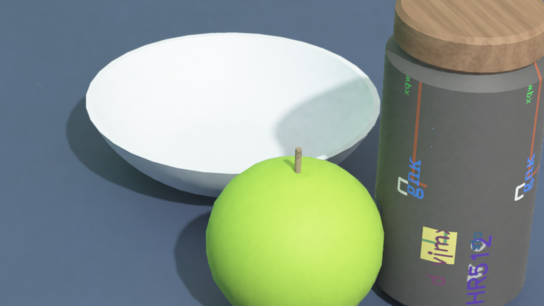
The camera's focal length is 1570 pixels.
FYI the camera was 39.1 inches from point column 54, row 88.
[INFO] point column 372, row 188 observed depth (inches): 35.4
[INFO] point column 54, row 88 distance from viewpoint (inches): 39.1
